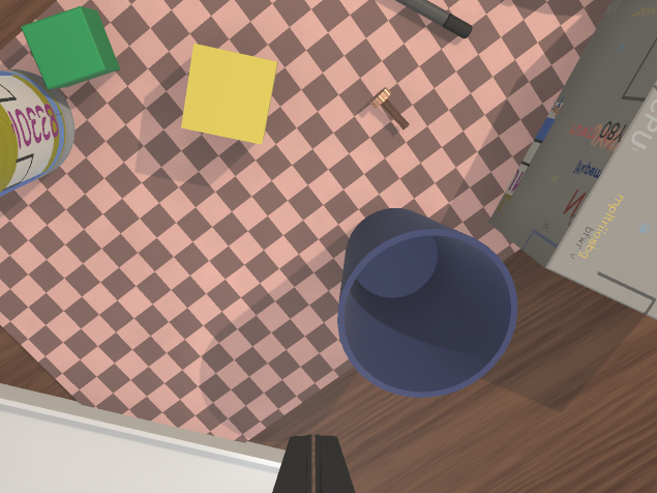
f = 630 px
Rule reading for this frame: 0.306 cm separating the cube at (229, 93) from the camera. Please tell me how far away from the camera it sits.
0.306 cm can't be right. It looks like about 0.306 m.
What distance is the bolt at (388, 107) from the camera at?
0.345 m
